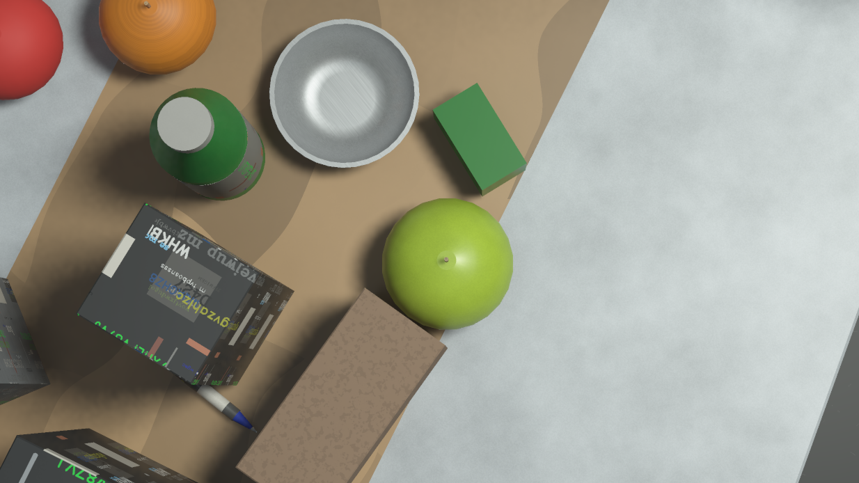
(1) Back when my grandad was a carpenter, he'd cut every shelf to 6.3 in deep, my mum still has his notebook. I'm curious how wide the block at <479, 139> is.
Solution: roughly 1.3 in
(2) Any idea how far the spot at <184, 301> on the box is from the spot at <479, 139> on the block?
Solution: roughly 9.8 in
